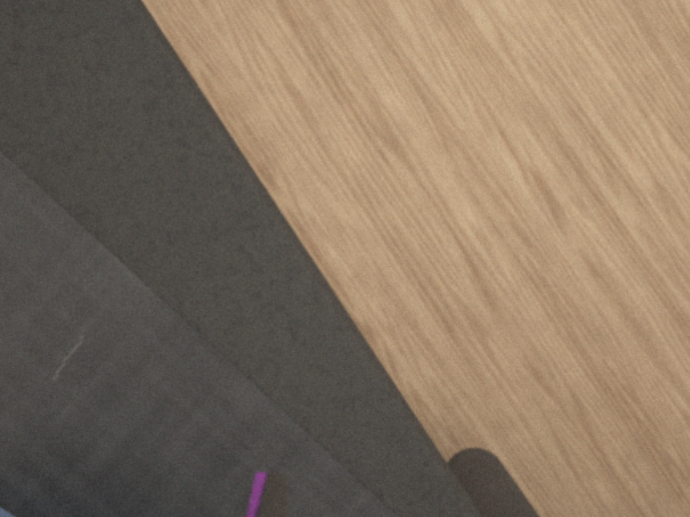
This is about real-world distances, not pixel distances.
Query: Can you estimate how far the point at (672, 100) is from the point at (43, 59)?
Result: 32.4 inches
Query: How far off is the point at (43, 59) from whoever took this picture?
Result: 5.7 inches
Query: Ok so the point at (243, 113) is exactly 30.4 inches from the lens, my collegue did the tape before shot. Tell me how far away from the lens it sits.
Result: 30.4 inches
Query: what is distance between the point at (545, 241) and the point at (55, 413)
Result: 27.9 inches
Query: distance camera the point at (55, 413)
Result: 5.6 inches
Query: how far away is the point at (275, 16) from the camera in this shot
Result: 30.5 inches
